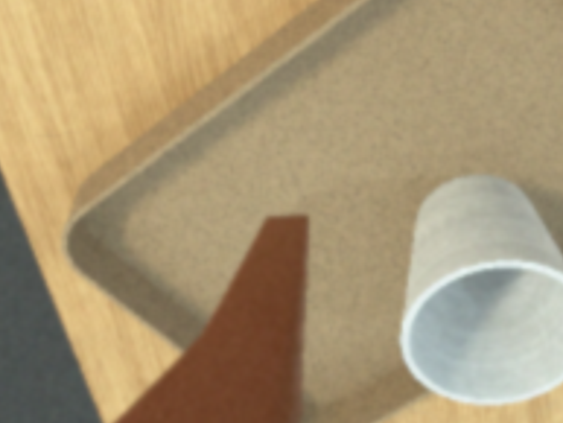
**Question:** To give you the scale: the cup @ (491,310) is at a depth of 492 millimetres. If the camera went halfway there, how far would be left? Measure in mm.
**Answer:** 246 millimetres

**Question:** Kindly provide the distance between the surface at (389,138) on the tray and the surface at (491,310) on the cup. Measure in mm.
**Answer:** about 104 millimetres

